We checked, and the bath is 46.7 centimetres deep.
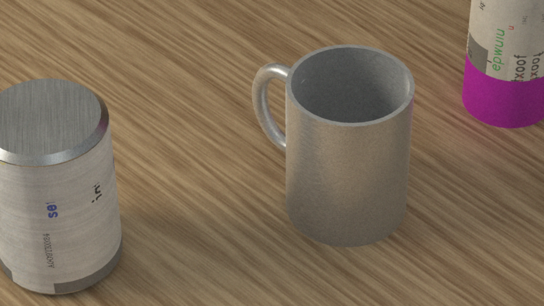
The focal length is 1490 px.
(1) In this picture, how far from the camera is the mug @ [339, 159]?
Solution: About 85.7 centimetres
